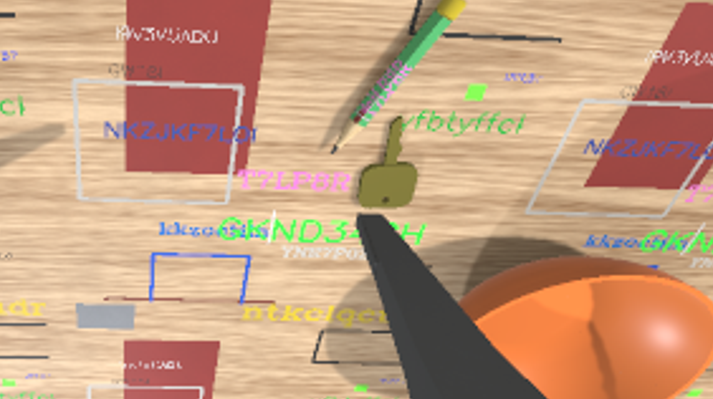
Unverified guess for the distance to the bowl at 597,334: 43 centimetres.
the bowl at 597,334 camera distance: 41.6 centimetres.
